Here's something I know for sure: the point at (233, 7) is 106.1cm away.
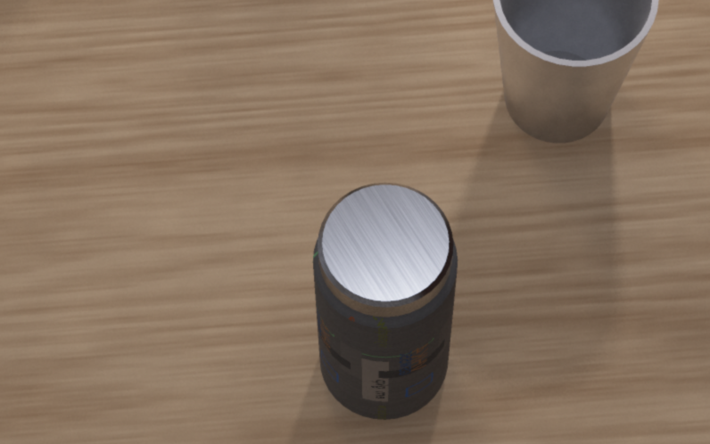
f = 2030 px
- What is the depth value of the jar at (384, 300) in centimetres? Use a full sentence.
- The distance between the lens and the jar at (384, 300) is 83.6 cm.
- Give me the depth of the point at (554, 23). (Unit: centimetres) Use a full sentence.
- The camera is separated from the point at (554, 23) by 102.4 cm.
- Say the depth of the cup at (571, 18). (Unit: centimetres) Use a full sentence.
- The range from the camera to the cup at (571, 18) is 101.9 cm.
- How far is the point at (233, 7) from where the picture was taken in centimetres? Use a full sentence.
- Relative to the camera, the point at (233, 7) sits at a depth of 106.1 cm.
